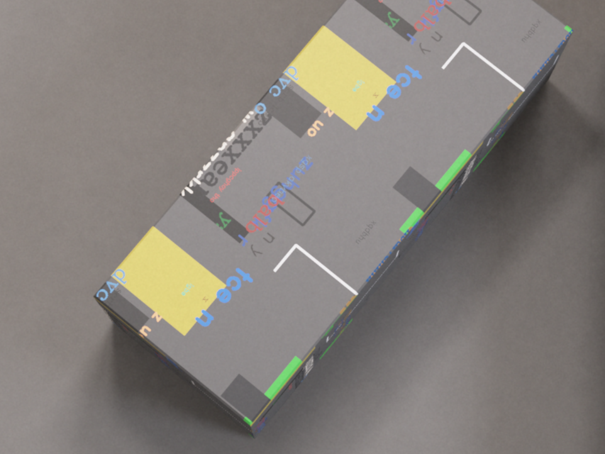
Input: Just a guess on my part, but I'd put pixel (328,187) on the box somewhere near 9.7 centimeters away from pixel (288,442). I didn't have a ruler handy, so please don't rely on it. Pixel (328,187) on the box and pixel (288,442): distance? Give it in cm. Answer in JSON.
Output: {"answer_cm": 11.4}
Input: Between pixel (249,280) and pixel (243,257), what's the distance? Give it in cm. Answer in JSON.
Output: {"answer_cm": 0.9}
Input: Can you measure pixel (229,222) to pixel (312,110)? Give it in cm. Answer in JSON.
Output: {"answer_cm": 5.3}
